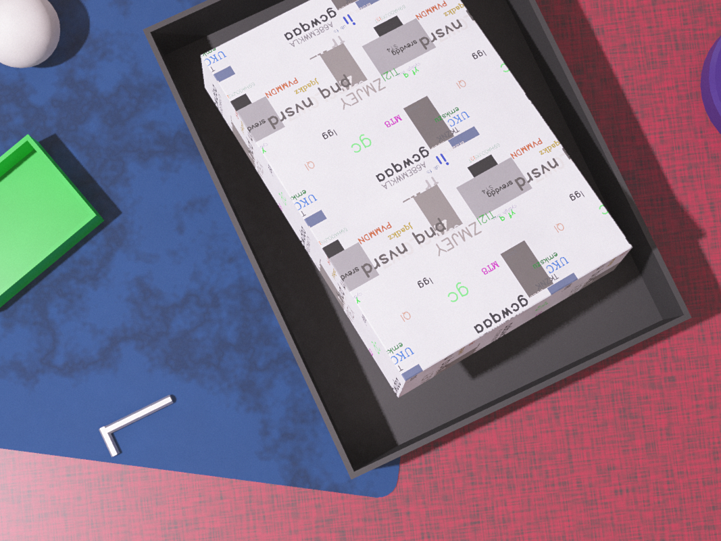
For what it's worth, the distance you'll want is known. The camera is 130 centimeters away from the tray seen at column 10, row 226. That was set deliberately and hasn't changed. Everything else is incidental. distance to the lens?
130 centimeters, going by the figure you gave.
